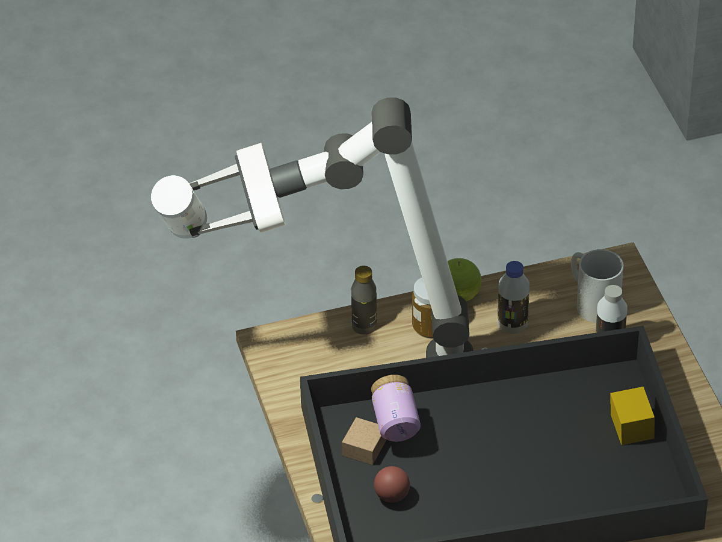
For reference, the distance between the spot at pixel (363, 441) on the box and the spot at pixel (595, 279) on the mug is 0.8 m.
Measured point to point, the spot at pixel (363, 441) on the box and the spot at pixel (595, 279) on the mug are 0.8 m apart.
